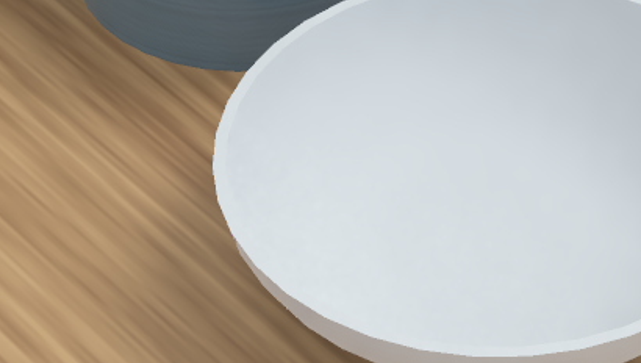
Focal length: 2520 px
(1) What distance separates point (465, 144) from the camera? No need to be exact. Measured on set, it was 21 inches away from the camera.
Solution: 21 inches
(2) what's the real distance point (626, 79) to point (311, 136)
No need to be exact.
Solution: roughly 3 inches
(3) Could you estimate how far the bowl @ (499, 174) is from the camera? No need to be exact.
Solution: roughly 21 inches
